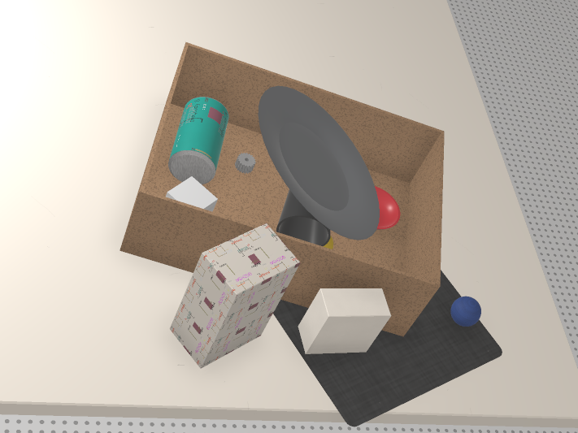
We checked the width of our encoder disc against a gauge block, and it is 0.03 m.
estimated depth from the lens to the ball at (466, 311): 1.42 m
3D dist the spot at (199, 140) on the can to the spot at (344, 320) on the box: 0.33 m
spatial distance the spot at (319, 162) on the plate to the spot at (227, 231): 0.2 m
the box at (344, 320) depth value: 1.29 m
